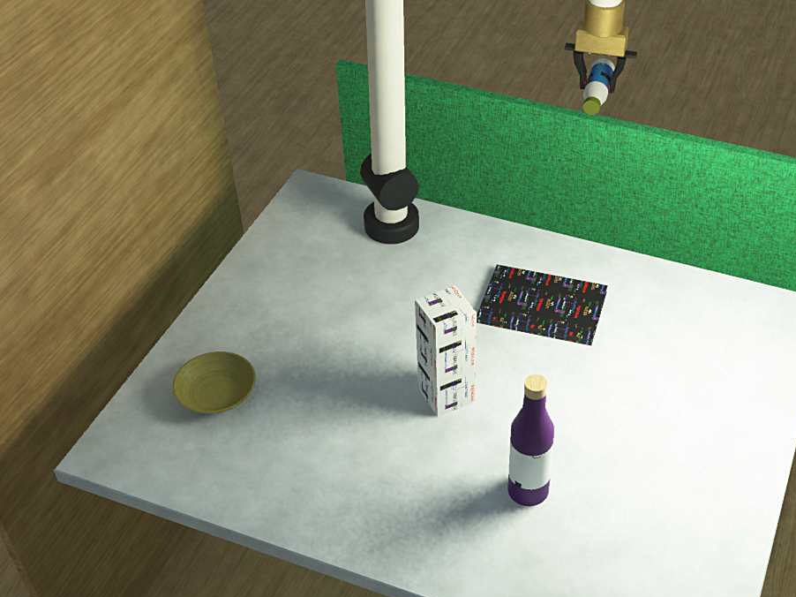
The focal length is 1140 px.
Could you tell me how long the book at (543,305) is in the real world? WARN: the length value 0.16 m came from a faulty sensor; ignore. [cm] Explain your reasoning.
Distance ≈ 190.1 cm
Opposite edges: (485, 292), (600, 315)
Size in pixels = √((600 − 485)² + (315 − 292)²) = 117 px
True size = distance × size in pixels ÷ focal length = 190.1 × 117 ÷ 1140 = 19.5 cm
